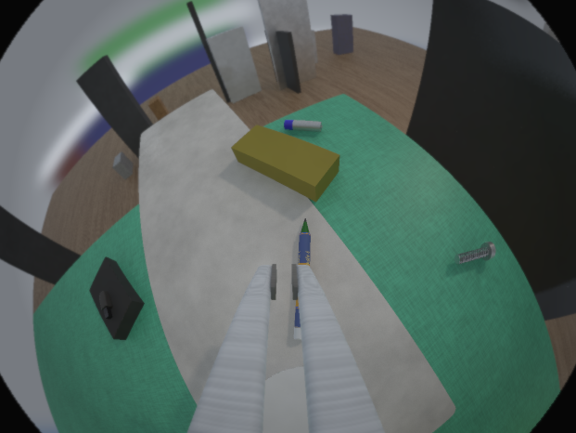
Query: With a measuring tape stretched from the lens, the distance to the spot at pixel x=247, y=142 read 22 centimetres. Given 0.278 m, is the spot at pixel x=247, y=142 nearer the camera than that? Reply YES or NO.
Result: YES
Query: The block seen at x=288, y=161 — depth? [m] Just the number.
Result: 0.195
